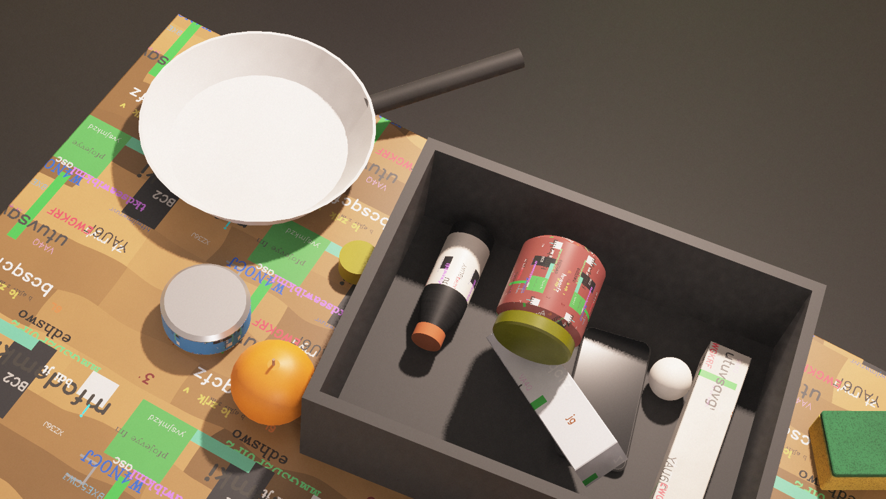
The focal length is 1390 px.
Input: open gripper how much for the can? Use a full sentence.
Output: Measured across, the can comes to 0.08 m.
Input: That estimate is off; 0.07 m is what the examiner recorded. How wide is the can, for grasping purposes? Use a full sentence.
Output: Edge to edge, the can spans 0.07 m.
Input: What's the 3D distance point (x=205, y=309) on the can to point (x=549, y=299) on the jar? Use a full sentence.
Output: Measured point to point, point (x=205, y=309) on the can and point (x=549, y=299) on the jar are 0.27 m apart.
